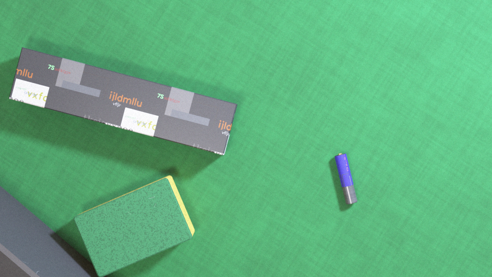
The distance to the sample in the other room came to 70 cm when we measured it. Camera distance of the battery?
66.6 cm
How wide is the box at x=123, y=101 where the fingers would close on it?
4.5 cm
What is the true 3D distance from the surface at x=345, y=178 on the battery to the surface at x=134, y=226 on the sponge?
18.8 cm
